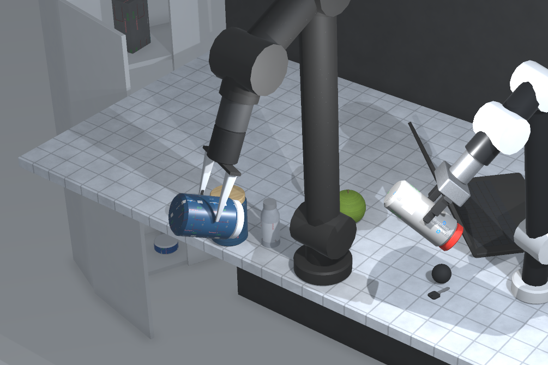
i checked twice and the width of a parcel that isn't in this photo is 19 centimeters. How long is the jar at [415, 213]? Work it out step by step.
Distance ≈ 238.3 cm
Edges: (389, 189), (456, 241)
Apparent size = √((456 − 389)² + (241 − 189)²) = 85 px
Focal length ≈ 1270 px
True size = distance × apparent size / focal length = 238.3 × 85 / 1270 = 15.9 cm
